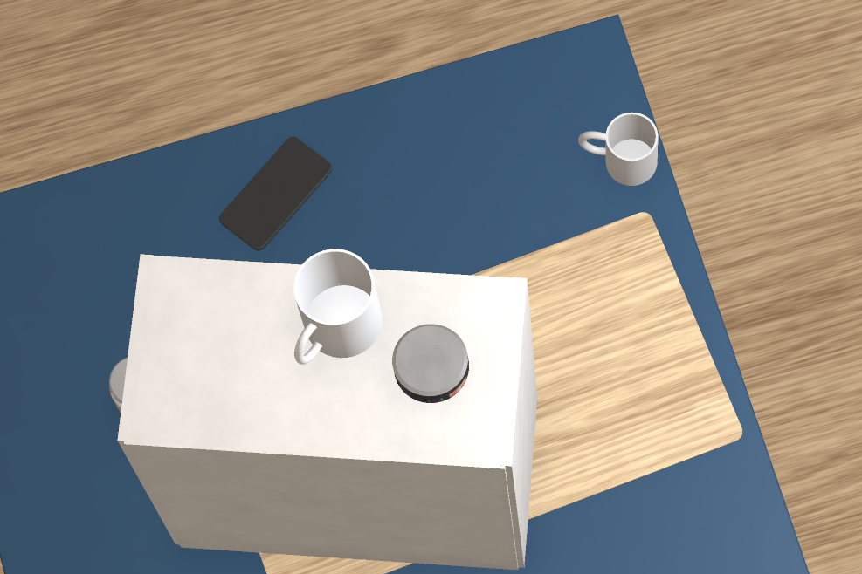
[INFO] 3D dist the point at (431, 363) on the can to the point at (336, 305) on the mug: 0.14 meters
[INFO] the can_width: 0.08 meters
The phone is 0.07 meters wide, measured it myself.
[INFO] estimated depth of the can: 3.16 meters
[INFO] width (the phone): 0.07 meters
